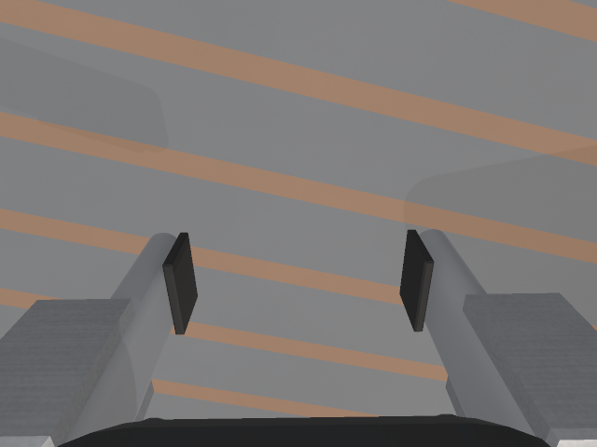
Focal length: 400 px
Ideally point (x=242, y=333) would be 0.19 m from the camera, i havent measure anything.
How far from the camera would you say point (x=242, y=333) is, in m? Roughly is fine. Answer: I'd estimate 0.2 m.
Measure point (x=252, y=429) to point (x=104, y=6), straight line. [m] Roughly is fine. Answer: I get 0.15 m.
